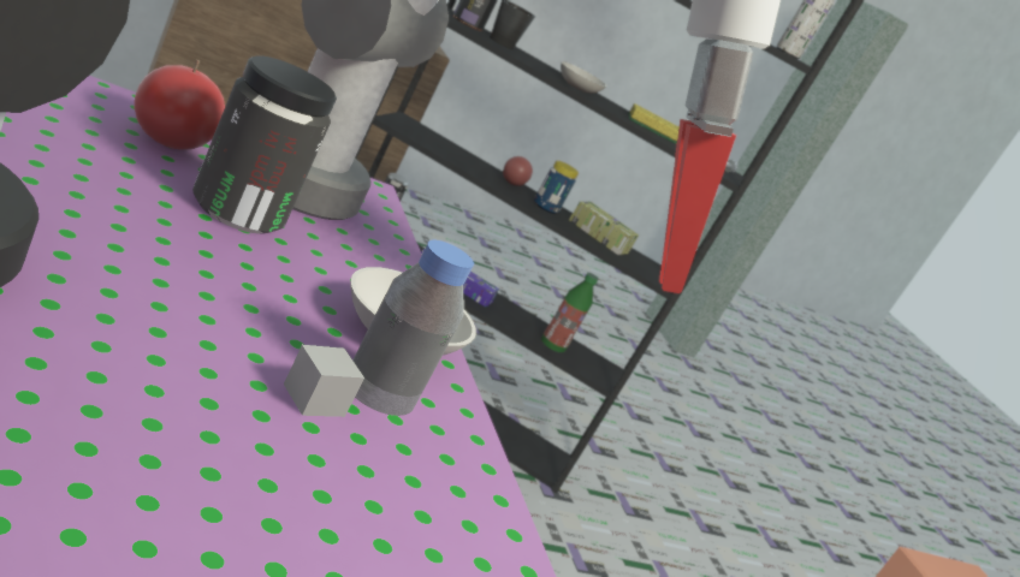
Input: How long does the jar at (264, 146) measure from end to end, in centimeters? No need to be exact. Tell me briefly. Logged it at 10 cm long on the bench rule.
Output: 10 cm, going by the figure you gave.
